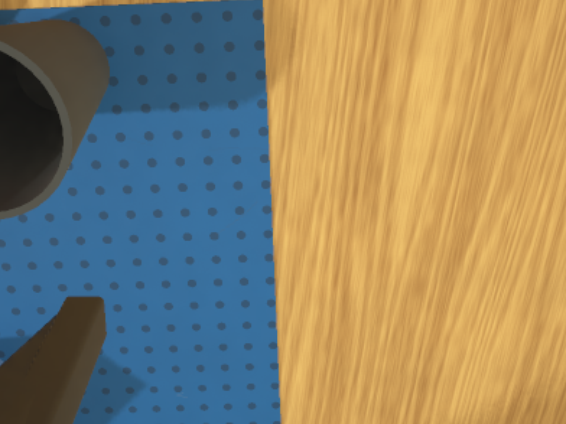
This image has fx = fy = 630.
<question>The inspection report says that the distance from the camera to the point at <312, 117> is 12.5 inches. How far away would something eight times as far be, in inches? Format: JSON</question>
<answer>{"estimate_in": 100}</answer>
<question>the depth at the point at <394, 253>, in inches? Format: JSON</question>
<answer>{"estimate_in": 13.9}</answer>
